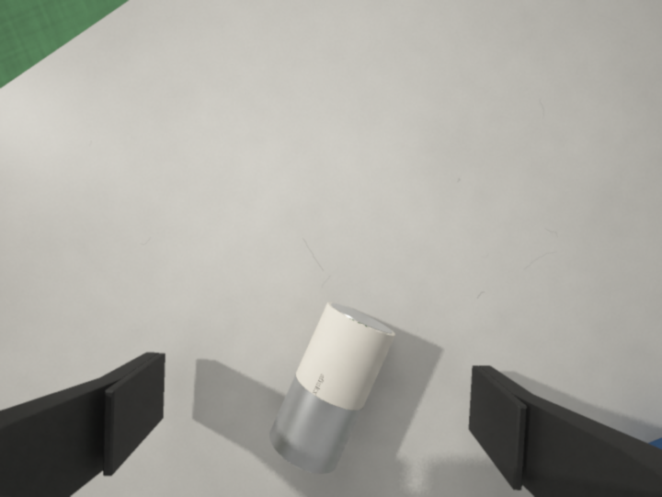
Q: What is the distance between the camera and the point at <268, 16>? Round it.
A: 14cm
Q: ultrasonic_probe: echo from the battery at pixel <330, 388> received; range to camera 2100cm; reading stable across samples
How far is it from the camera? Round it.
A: 2100cm can't be right. It looks like about 12cm.
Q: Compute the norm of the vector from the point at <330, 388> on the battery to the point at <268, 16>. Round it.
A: 14cm
